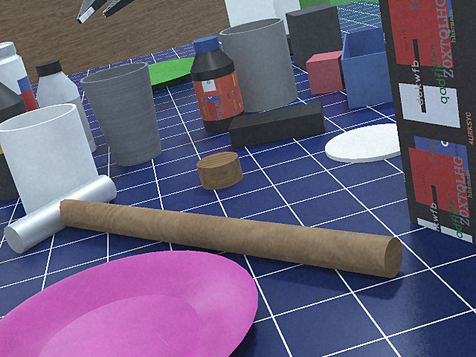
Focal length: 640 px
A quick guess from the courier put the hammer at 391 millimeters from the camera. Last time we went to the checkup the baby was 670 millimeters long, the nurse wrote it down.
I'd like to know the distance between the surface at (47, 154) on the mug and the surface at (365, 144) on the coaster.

300 millimeters

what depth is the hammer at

466 millimeters

